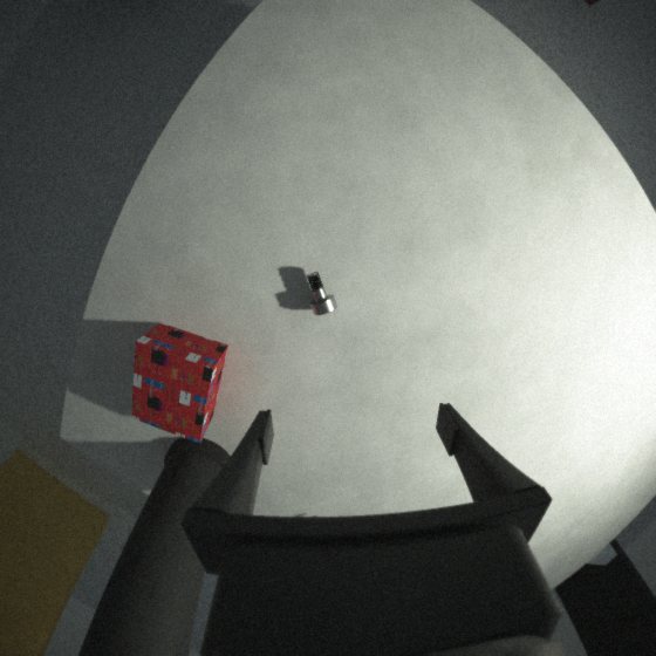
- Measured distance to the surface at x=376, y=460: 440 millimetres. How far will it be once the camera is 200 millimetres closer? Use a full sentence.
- That would be 240 millimetres.
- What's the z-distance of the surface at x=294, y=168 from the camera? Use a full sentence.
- The distance from the camera to the surface at x=294, y=168 is 315 millimetres.
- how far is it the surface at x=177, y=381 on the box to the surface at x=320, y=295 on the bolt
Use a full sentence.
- In the real scene, the surface at x=177, y=381 on the box and the surface at x=320, y=295 on the bolt are separated by 176 millimetres, point to point.
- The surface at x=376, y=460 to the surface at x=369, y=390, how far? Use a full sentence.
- Measured in 3D, the distance from the surface at x=376, y=460 to the surface at x=369, y=390 is 119 millimetres.
